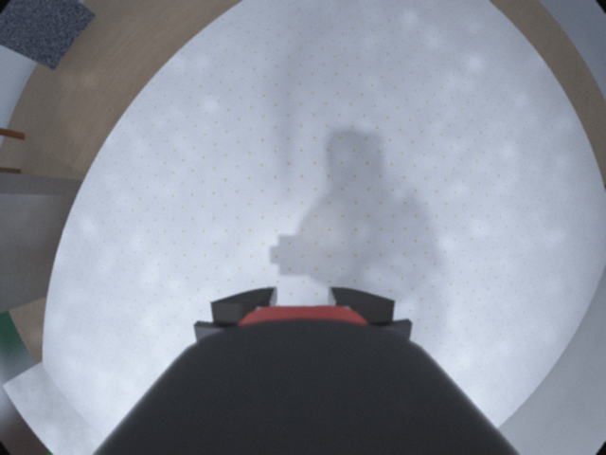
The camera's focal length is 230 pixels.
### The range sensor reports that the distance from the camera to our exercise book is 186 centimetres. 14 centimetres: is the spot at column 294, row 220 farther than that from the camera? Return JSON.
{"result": true}

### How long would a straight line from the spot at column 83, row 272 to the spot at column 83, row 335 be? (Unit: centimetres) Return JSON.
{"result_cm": 13}

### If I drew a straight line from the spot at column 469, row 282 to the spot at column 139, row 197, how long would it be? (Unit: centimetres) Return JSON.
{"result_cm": 38}

